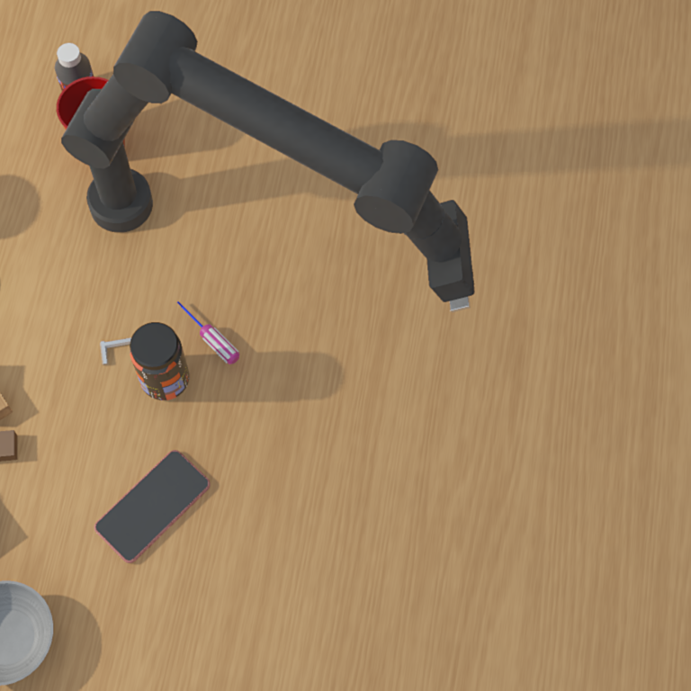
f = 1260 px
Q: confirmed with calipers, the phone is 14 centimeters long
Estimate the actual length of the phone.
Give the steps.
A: Real size ≈ 14.0 cm (from the question)
So the length is 14.0 cm.
